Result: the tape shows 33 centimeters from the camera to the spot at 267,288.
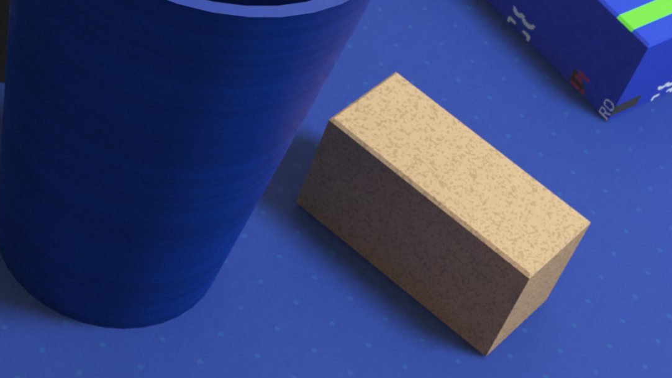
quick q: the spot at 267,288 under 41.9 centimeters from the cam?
yes

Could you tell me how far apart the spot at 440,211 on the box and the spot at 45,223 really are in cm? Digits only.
6.9

